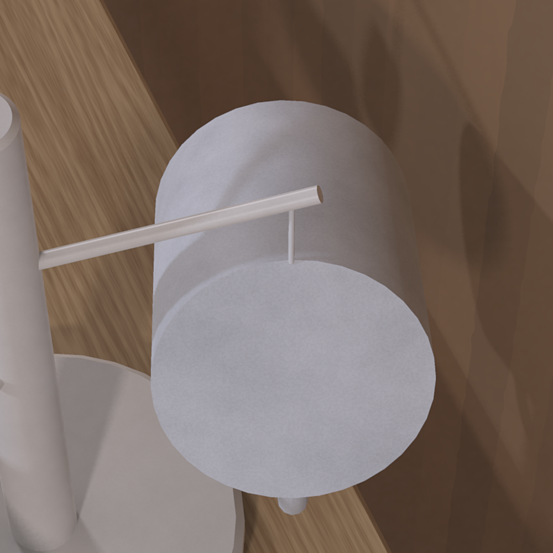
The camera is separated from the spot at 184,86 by 1259 mm.
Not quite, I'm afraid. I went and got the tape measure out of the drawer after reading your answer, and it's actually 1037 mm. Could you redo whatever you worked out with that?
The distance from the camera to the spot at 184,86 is 1037 mm.
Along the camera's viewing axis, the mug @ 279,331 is 617 mm out.
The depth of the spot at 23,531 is 704 mm.
